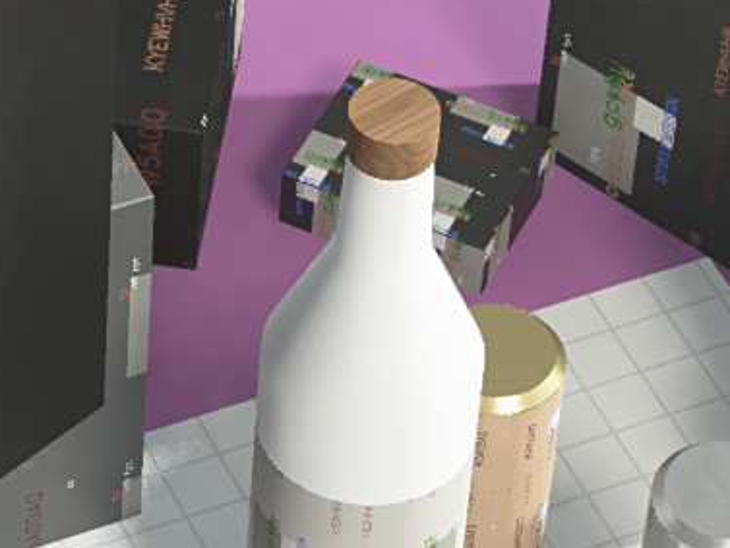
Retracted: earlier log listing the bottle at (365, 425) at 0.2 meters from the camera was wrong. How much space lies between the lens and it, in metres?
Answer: 1.6 meters
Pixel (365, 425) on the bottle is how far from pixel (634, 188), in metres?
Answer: 0.4 meters
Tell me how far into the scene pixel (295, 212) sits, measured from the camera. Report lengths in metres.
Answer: 2 meters
